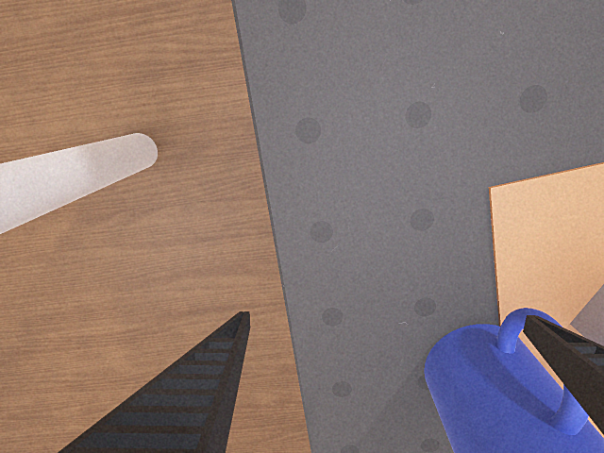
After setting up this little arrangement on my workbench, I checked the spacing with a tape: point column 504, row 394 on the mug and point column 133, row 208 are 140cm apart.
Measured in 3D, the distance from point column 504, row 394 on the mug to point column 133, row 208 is 140cm.
